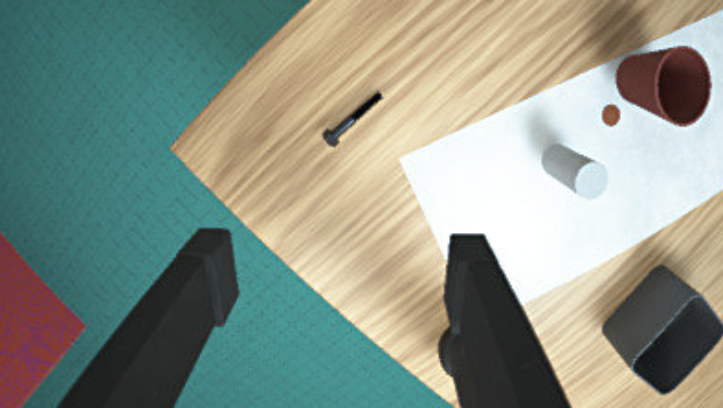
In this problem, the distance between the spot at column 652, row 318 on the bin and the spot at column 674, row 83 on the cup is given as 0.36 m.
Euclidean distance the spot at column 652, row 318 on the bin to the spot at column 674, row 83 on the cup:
0.36 m
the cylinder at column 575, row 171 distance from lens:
0.47 m
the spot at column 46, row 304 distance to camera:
1.63 m
